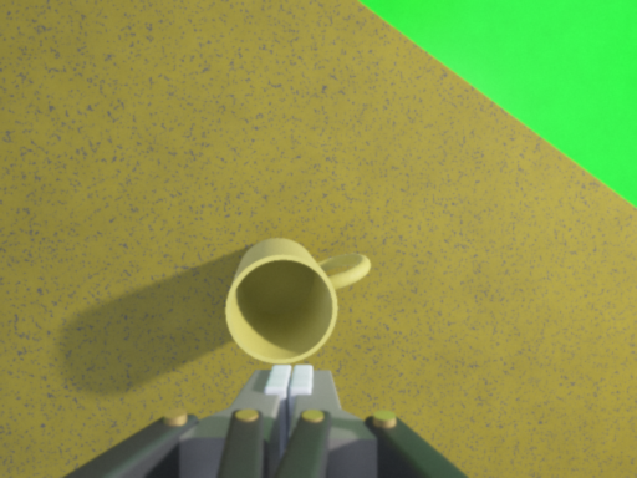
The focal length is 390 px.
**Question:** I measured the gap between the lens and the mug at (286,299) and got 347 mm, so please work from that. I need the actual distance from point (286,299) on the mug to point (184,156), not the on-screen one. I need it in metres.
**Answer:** Roughly 0.149 m

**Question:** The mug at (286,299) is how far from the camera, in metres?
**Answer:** 0.347 m

